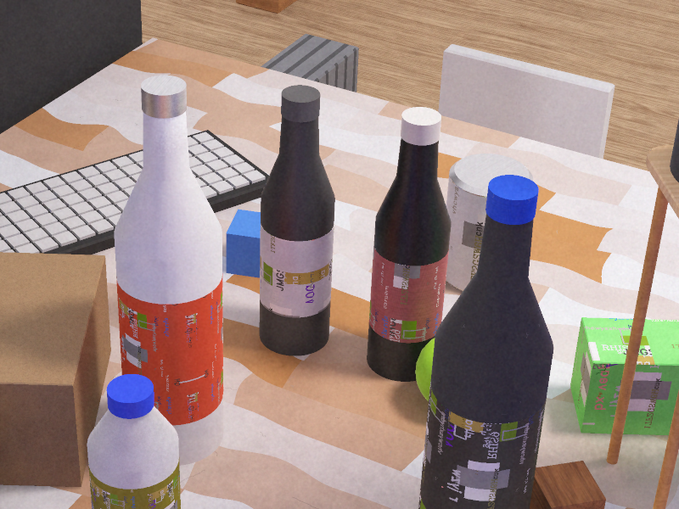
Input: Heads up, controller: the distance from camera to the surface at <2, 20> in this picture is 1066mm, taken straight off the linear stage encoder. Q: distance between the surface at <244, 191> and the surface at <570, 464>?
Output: 356mm
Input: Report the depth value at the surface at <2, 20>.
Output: You said it's 1066mm.
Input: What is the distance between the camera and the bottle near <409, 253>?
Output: That's 790mm.
